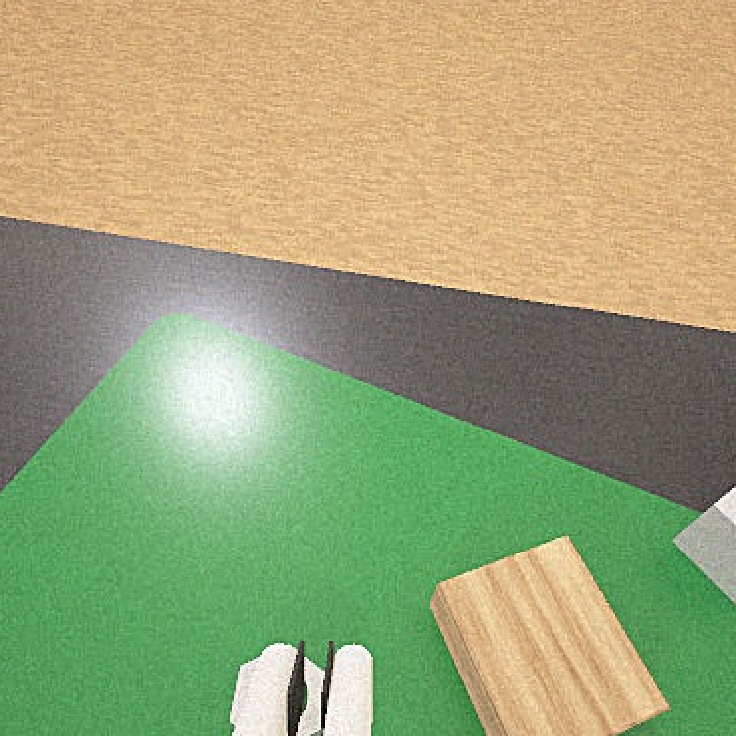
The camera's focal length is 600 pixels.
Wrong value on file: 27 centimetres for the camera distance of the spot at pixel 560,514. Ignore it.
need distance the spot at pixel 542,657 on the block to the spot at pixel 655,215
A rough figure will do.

166 centimetres.

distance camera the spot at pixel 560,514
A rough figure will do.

22 centimetres.

